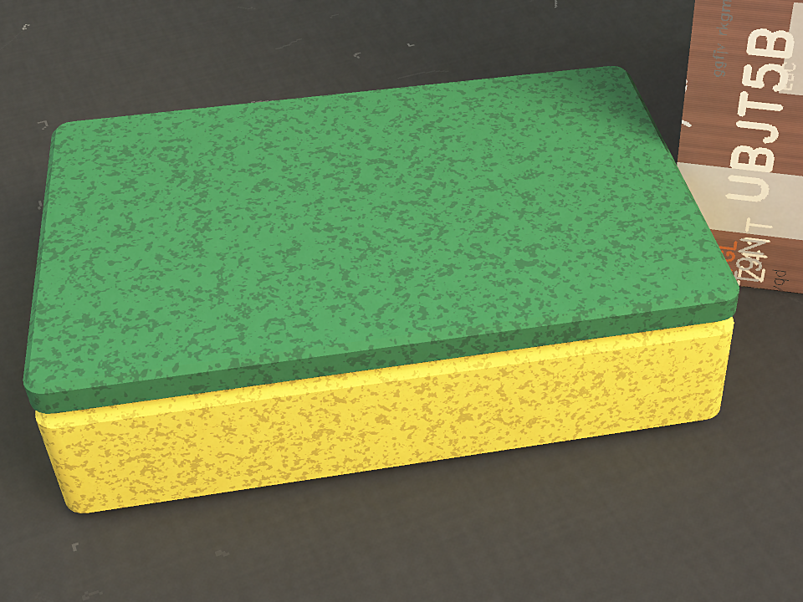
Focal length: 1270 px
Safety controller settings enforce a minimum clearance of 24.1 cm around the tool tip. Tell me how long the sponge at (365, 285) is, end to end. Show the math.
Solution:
Depth ~ 19.4 cm
Edges: (29, 324), (706, 222)
Size in pixels = sqrt((706 - 29)**2 + (324 - 222)**2) = 685 px
Real size = depth * size in pixels / focal length = 19.4 * 685 / 1270 = 10.5 cm
